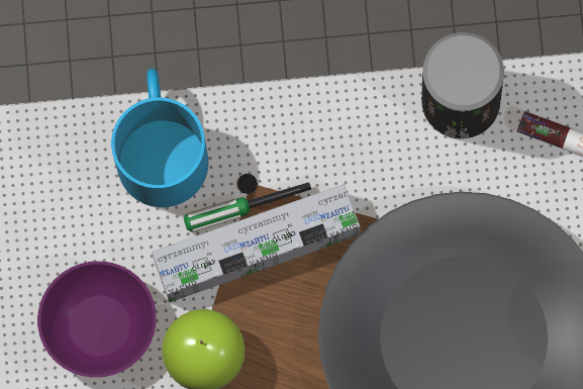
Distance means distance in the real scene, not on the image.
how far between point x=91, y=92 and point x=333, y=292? around 0.99 m
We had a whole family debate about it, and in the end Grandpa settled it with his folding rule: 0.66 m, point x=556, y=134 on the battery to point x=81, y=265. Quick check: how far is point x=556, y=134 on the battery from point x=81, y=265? 0.66 m
